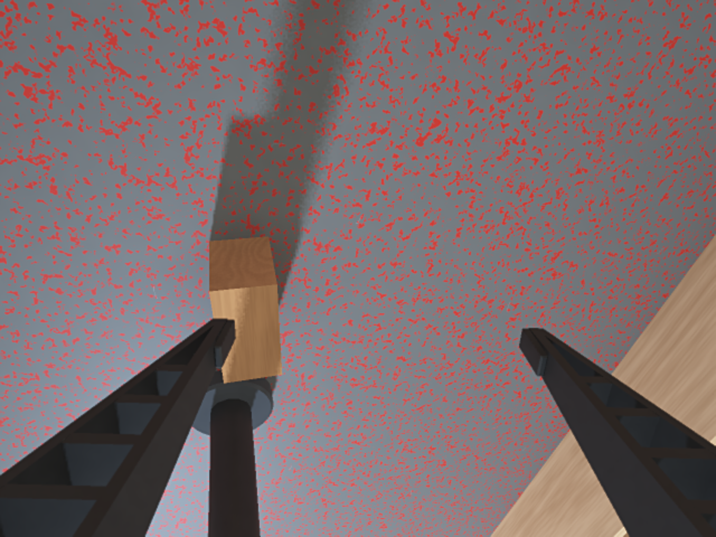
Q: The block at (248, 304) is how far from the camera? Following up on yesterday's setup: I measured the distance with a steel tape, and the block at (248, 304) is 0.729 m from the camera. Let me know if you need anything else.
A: 0.729 m.
